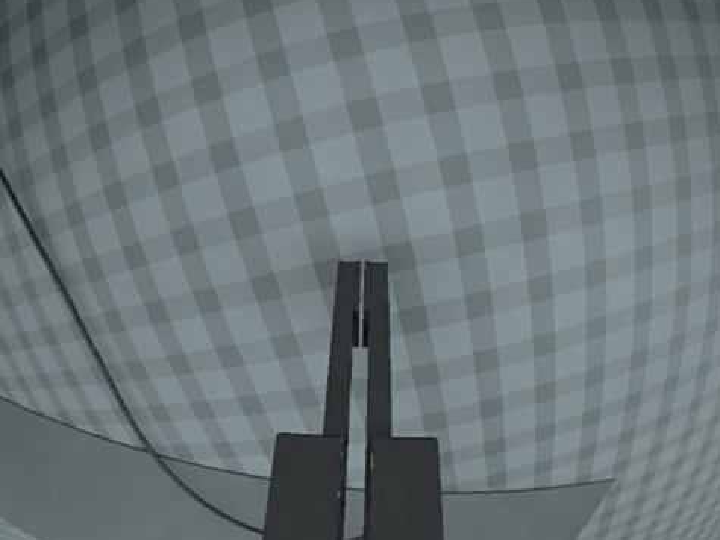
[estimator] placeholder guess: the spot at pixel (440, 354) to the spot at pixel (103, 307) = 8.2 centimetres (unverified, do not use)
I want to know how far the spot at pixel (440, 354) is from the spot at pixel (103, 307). 16.3 centimetres
